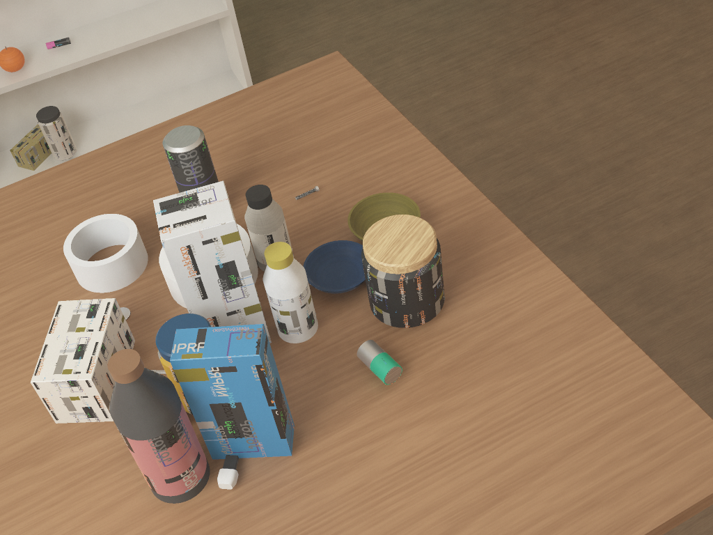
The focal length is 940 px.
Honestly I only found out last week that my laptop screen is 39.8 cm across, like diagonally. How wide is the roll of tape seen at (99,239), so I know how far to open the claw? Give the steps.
Distance: about 117.8 cm
Endpoints: (72, 270), (140, 236)
Apparent span = sqrt((140 - 72)^2 + (270 - 236)^2) = 76 px
Actual span = distance * apparent span / focal length = 117.8 * 76 / 940 = 9.5 cm
